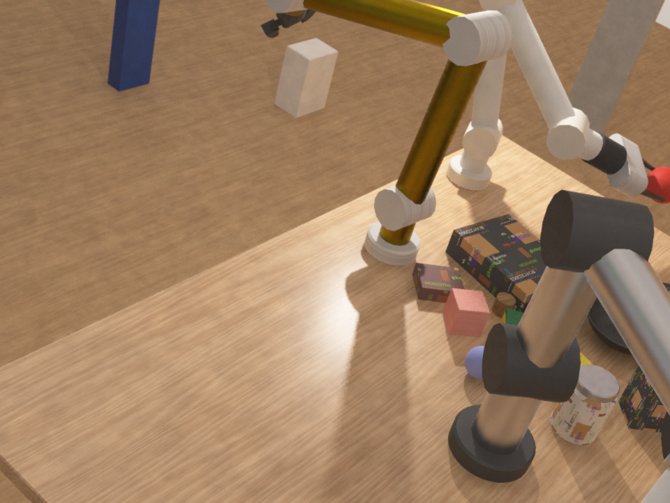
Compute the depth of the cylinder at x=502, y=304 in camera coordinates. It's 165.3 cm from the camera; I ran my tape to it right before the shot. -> 165.3 cm
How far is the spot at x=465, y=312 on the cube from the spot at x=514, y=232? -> 28.7 cm
